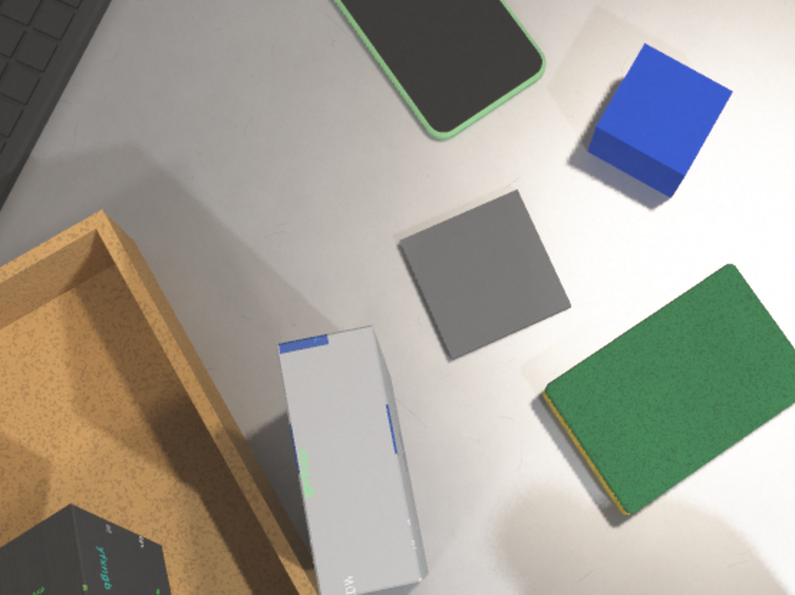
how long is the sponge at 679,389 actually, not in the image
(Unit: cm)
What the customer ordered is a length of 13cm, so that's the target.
Along its longest axis, the sponge at 679,389 measures 11.4cm.

